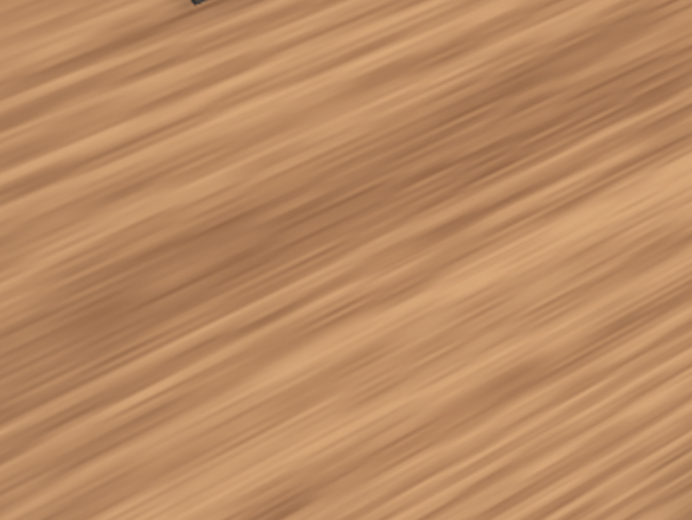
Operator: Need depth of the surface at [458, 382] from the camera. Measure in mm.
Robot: 180 mm.
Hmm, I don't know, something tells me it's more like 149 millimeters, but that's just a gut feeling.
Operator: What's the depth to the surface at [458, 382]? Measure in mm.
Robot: 180 mm.
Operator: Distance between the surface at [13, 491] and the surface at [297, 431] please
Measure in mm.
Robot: 47 mm.
